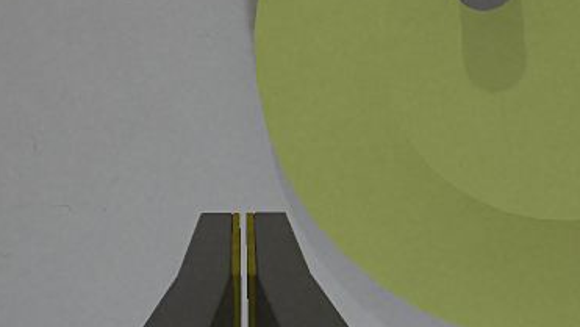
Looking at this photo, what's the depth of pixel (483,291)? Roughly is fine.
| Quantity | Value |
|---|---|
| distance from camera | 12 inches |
That's 12 inches.
